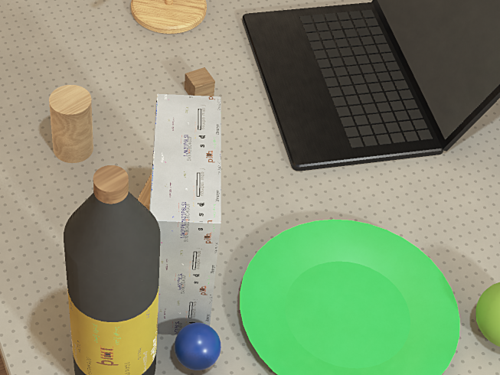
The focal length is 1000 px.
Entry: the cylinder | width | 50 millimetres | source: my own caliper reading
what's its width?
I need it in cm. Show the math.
Physical size ≈ 5.0 cm (from the question)
No estimate is needed, so the answer is 5.0 cm.
